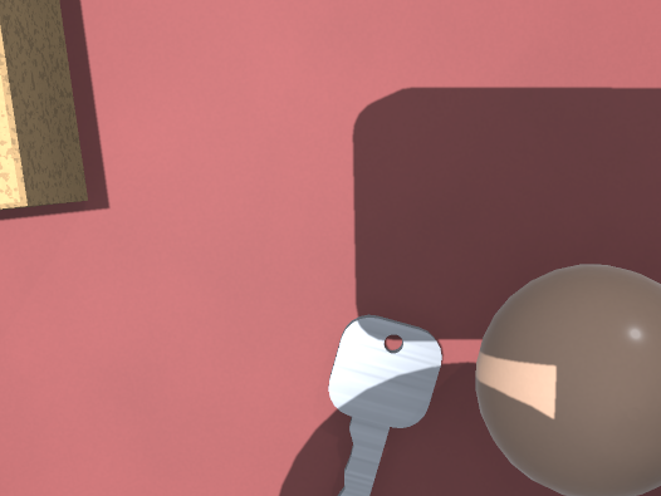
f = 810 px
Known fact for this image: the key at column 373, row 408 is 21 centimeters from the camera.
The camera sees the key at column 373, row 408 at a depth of 21 centimeters.
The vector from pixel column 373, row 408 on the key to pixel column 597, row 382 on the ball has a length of 7 centimeters.
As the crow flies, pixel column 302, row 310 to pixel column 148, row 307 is 4 centimeters.
